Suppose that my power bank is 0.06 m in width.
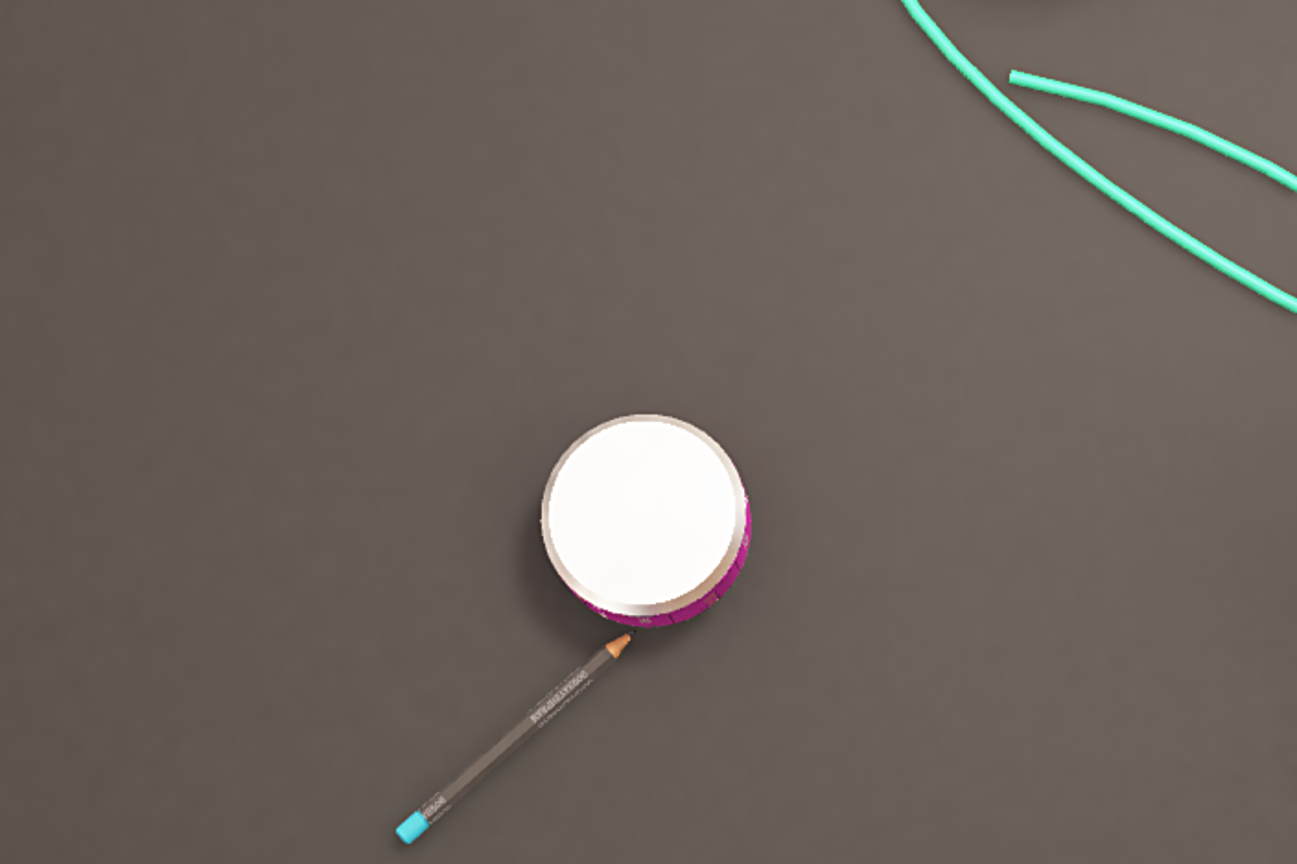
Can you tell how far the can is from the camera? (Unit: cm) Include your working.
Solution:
Real size ~ 8.4 cm
Opposite edges: (554, 566), (737, 475)
Size in pixels = sqrt((737 - 554)**2 + (566 - 475)**2) = 204 px
Focal length ~ 2960 px
Depth = focal length * real size / size in pixels = 2960 * 8.4 / 204 = 121.9 cm
